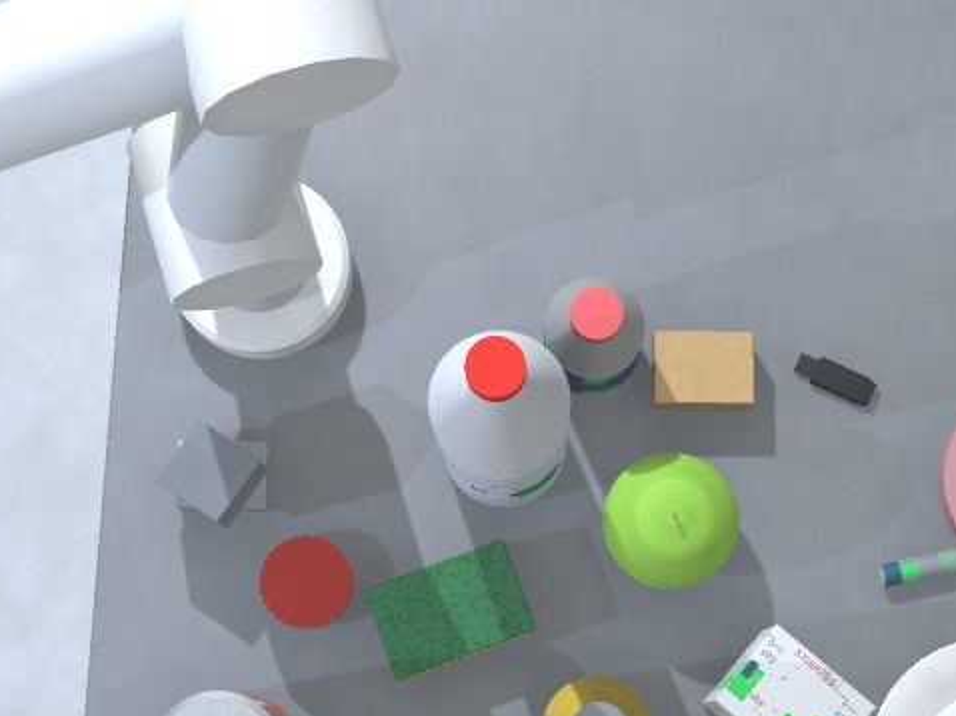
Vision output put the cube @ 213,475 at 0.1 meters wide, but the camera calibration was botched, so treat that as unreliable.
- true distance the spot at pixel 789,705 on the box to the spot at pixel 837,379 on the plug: 0.22 meters.
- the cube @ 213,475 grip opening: 0.05 meters.
